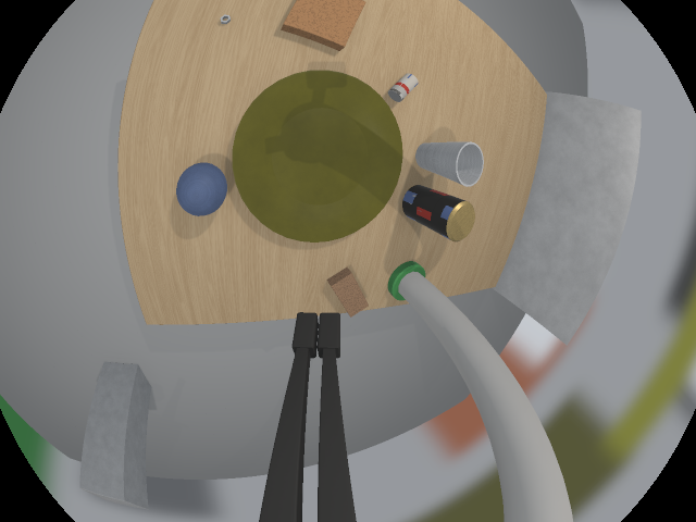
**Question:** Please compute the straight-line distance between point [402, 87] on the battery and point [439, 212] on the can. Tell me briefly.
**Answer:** 0.204 m or so.

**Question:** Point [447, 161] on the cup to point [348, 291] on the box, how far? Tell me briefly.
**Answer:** About 0.276 m, straight-line.

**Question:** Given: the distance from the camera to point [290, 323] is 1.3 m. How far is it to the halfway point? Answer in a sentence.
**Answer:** Going by the figure you gave, it's 0.65 m.

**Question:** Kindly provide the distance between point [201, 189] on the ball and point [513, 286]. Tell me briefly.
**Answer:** Straight line: 0.859 m.

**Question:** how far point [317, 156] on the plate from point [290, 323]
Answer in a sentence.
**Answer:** It comes to 1.154 m.

